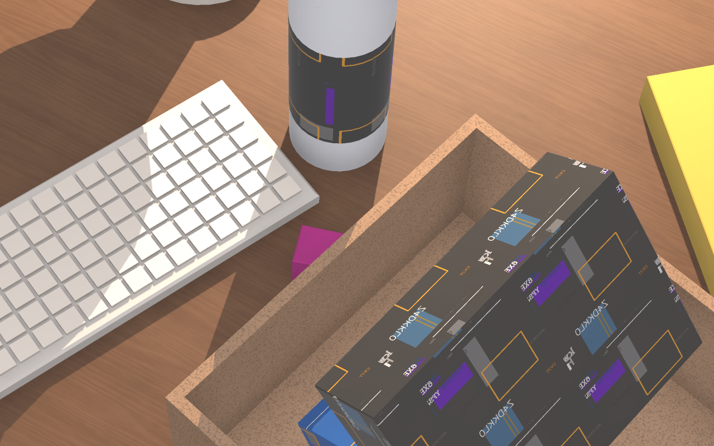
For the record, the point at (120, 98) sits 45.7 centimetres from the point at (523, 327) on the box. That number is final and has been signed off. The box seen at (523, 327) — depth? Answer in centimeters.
99.9
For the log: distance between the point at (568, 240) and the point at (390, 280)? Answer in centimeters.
26.2
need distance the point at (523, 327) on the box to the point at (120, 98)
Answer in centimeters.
45.7
